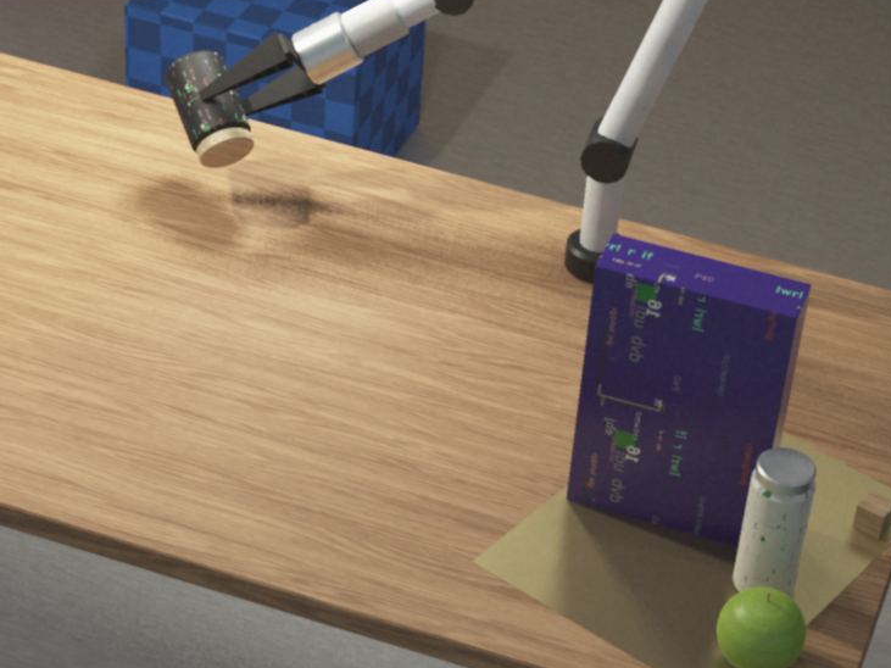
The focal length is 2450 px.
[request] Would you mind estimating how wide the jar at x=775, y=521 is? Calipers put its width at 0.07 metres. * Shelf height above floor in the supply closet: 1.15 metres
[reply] Based on your figure, 0.07 metres.
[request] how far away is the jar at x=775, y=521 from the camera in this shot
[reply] 2.69 metres.
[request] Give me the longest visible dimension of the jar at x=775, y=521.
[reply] It's 0.16 metres long.
